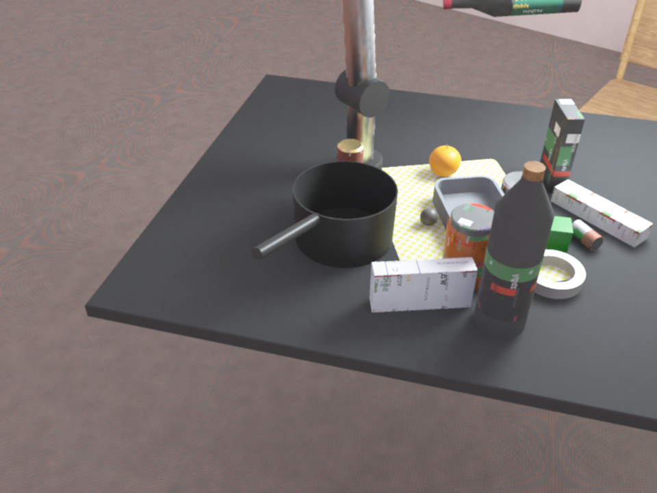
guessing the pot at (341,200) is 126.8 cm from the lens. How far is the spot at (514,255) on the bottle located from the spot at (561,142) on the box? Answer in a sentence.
A string stretched from the spot at (514,255) on the bottle to the spot at (561,142) on the box would measure 48 cm.
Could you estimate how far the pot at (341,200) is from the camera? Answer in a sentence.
In camera coordinates, the pot at (341,200) has a depth of 140.3 cm.
